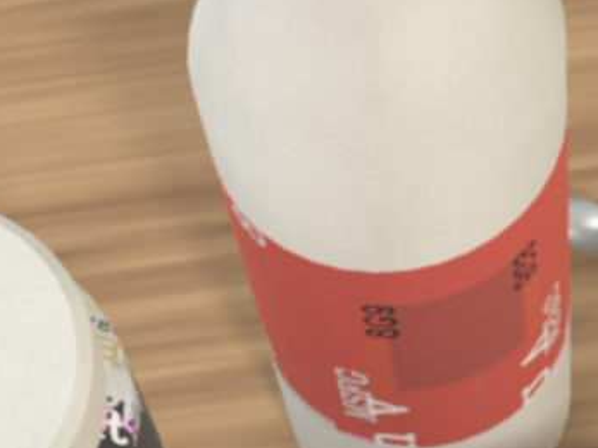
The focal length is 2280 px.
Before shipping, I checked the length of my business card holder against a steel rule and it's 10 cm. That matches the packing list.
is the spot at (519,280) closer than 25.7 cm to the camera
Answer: no
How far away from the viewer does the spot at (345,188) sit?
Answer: 34.7 cm
